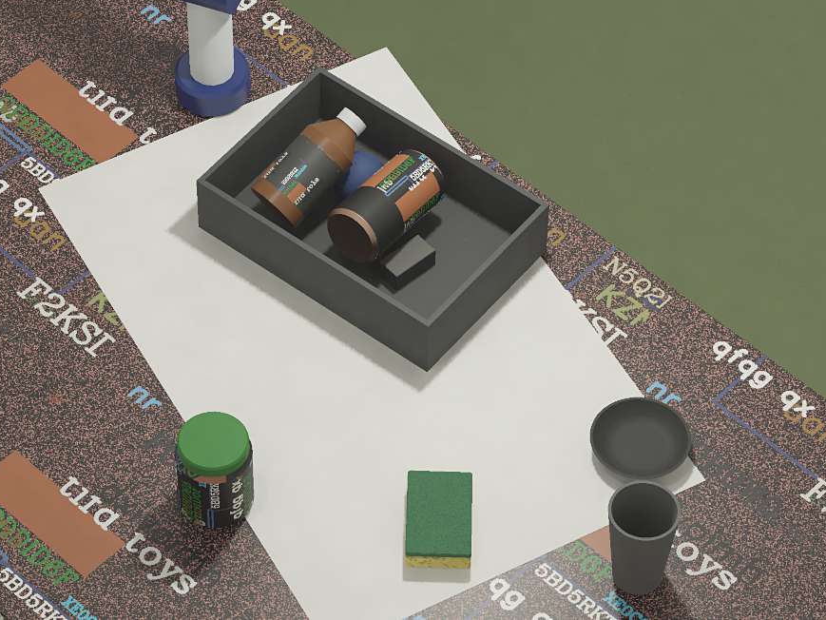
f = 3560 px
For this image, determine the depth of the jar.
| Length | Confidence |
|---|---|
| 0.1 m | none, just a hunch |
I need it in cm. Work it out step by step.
Actual size ≈ 11.5 cm
Edge pixels: (212, 412), (216, 527)
Size in the image = √((216 - 212)² + (527 - 412)²) = 115 px
Distance = focal length × actual size / size in the image = 3560 × 11.5 / 115 = 356.0 cm
